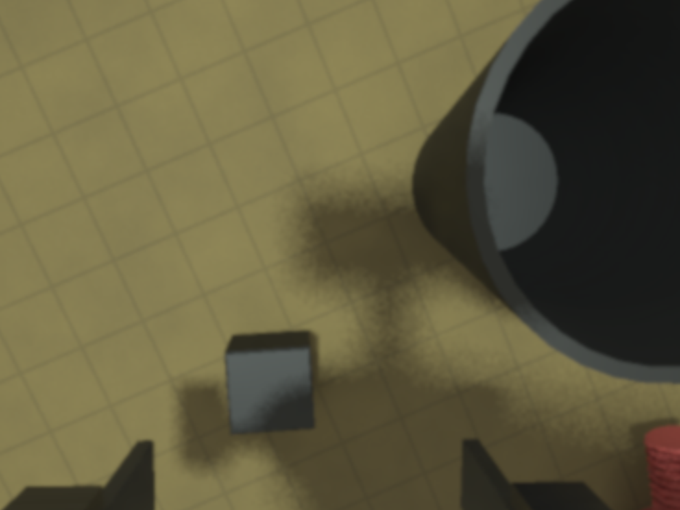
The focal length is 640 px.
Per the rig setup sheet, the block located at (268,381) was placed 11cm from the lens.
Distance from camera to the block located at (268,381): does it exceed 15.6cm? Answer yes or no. No.
